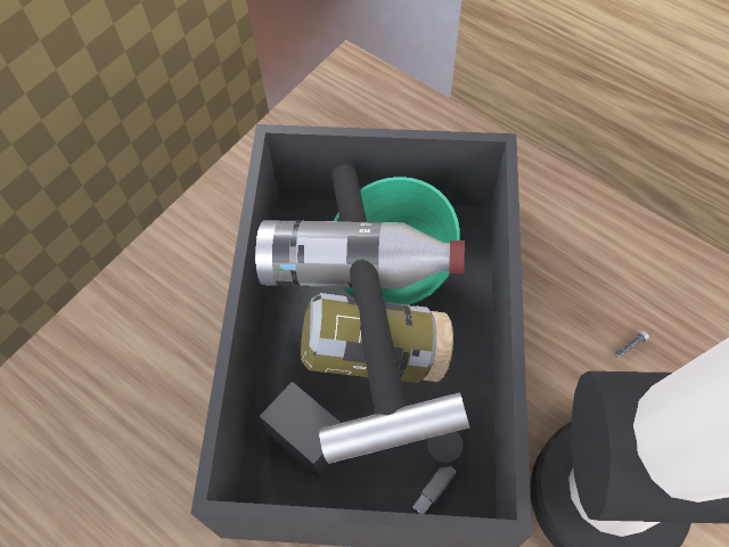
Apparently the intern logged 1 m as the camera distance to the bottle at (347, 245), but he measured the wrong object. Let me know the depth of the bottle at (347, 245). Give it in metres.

roughly 0.66 m

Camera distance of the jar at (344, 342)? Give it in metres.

roughly 0.62 m

